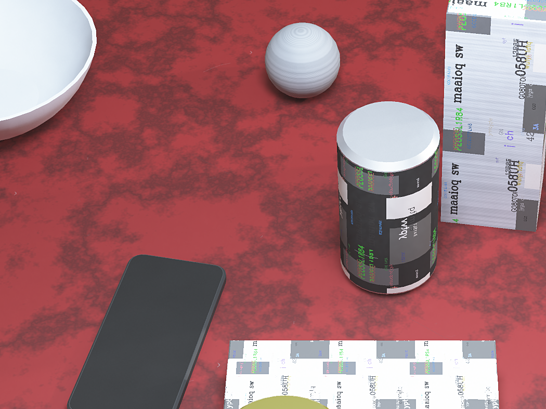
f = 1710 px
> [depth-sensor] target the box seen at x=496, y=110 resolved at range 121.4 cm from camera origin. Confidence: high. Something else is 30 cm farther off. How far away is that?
151.4 cm.
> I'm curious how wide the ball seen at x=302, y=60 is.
6 cm.
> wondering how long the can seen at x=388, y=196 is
14.4 cm.
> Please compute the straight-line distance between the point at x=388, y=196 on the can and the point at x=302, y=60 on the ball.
22.8 cm.
